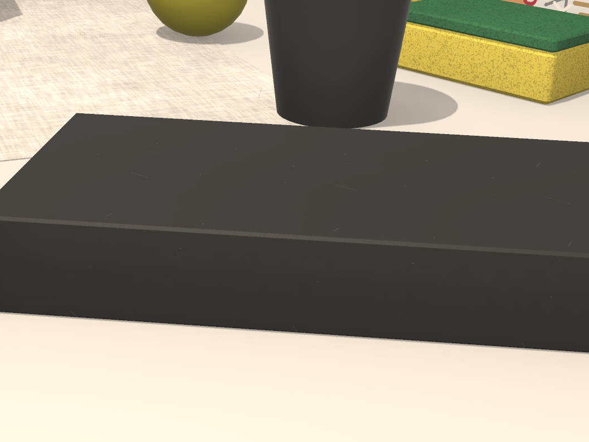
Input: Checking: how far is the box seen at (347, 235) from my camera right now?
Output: It's 23.9 cm away.
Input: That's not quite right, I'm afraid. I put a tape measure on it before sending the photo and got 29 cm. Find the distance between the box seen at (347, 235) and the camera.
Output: 29 cm.
